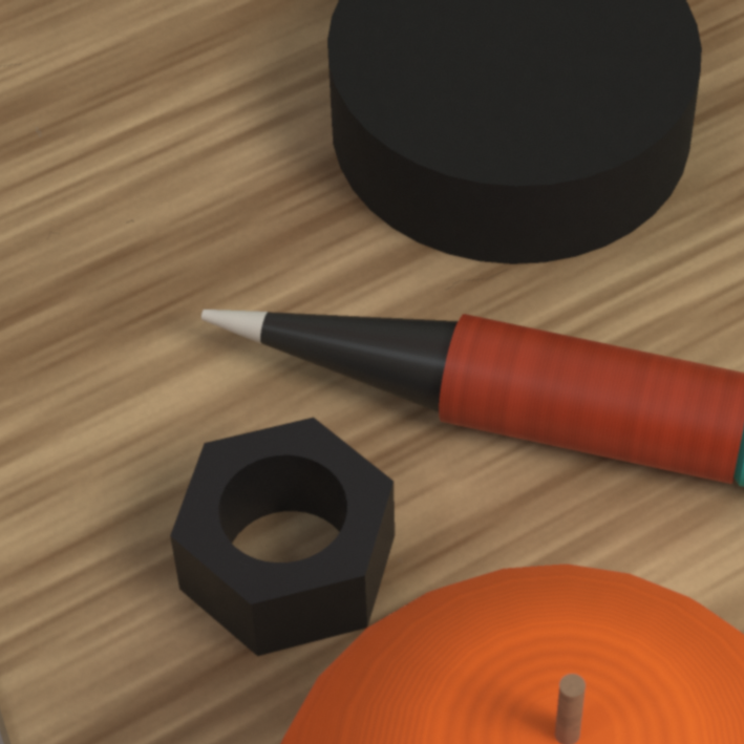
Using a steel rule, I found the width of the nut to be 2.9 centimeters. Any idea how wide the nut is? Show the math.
Physical span = 2.9 cm (from the question)
So the width is 2.9 cm.
